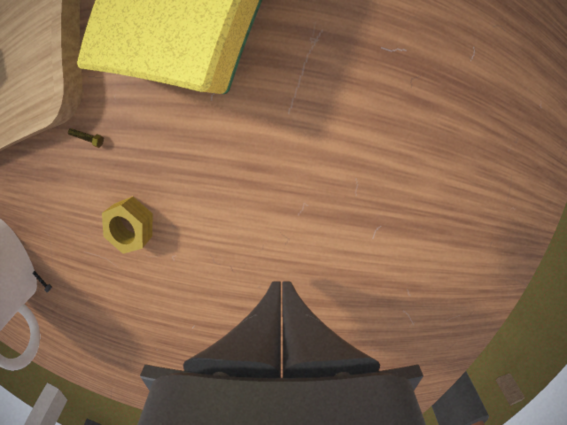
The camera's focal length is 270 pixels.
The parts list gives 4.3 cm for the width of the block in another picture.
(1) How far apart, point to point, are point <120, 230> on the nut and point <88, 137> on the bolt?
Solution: 5.5 cm
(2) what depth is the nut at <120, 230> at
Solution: 13.3 cm
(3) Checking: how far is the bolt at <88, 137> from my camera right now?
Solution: 11.2 cm
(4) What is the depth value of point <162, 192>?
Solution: 13 cm
